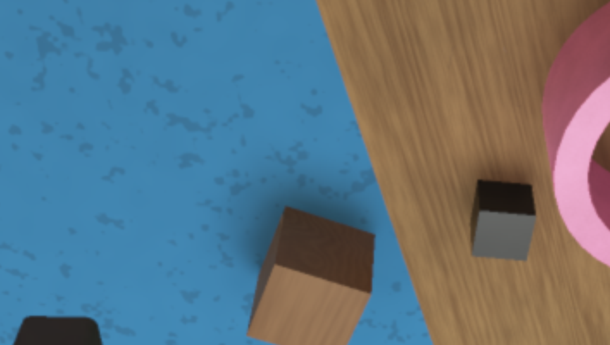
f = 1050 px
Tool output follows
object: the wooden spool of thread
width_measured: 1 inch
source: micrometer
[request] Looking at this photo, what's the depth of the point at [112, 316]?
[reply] 19 inches
